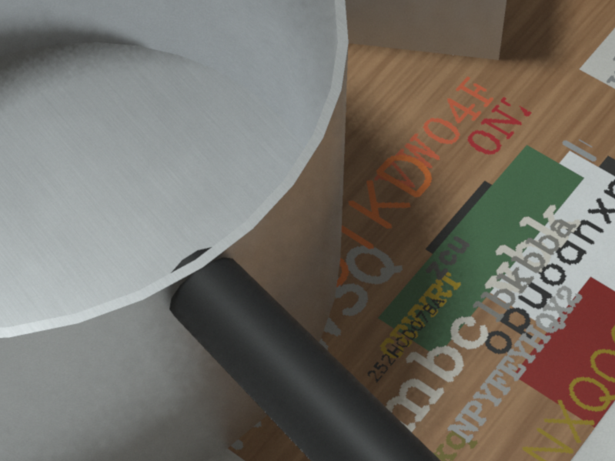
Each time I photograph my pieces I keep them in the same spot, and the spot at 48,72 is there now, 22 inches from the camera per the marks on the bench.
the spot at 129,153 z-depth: 21 inches.
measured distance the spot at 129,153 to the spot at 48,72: 2 inches.
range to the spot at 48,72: 22 inches.
